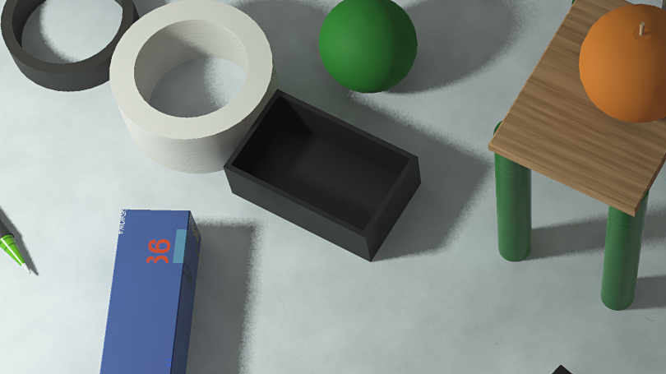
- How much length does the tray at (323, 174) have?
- The true length of the tray at (323, 174), not its pixel size, is 115 millimetres.
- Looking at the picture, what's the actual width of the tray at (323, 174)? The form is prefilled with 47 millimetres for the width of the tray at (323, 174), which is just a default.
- The true width of the tray at (323, 174) is 75 millimetres.
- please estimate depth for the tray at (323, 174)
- The camera is separated from the tray at (323, 174) by 1143 millimetres.
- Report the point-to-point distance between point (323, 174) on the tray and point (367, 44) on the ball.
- Straight-line distance, point (323, 174) on the tray to point (367, 44) on the ball: 94 millimetres.
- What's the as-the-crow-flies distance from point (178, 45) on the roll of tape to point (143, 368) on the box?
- The distance from point (178, 45) on the roll of tape to point (143, 368) on the box is 246 millimetres.
